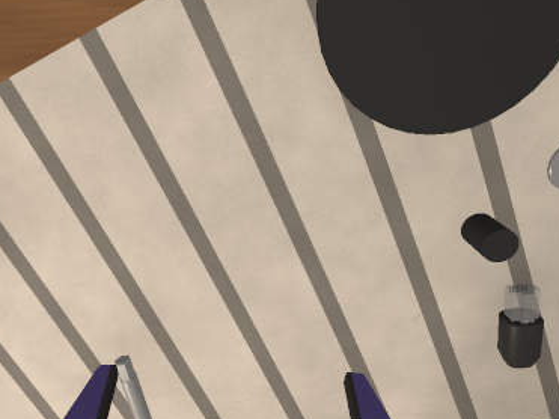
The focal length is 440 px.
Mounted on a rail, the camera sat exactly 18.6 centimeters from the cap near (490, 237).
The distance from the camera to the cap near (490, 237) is 18.6 centimeters.
